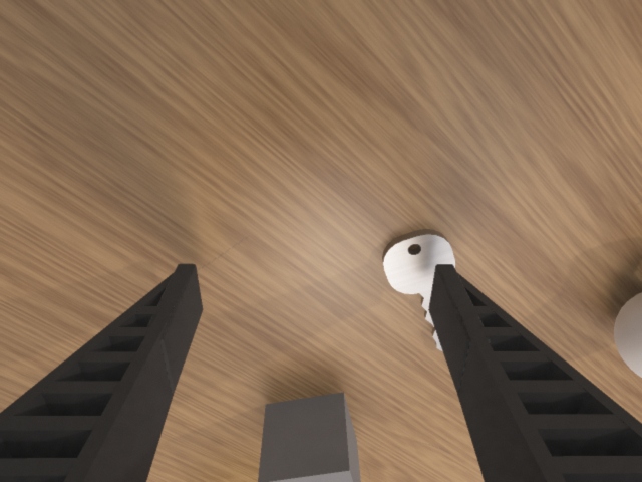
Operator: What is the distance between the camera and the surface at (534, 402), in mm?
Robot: 82 mm
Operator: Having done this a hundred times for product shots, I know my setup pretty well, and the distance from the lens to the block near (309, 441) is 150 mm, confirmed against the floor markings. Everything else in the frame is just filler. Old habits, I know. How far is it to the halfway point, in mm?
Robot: 75 mm
